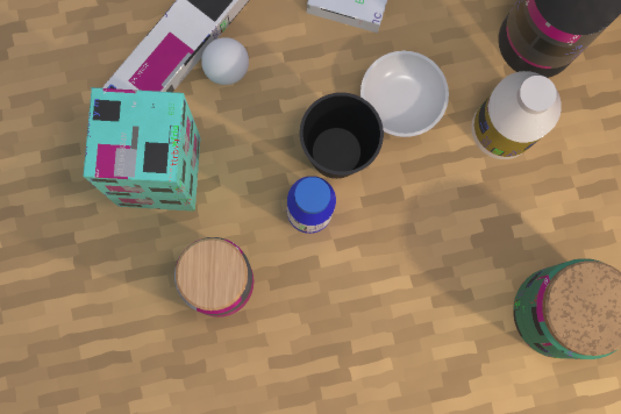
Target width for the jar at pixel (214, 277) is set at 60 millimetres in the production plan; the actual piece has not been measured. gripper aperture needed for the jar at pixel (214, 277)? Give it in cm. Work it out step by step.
Depth ~ 90.7 cm
Edge pixels: (175, 277), (252, 277)
Span in the image = 252 - 175 = 77 px
Focal length ~ 1100 px
True span = depth * span in the image / focal length = 90.7 * 77 / 1100 = 6.3 cm
